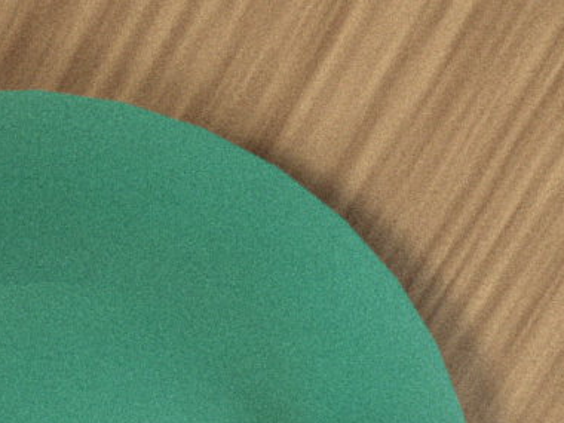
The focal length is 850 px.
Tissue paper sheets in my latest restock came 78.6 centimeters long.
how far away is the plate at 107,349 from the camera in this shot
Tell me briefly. Roughly 15.6 centimeters.
